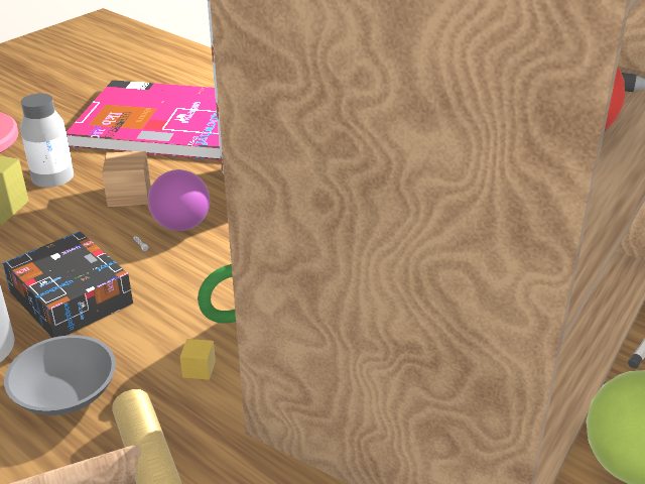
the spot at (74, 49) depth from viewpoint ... 46 in.
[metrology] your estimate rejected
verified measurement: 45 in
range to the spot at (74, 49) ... 45 in.
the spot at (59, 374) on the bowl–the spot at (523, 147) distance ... 16 in.
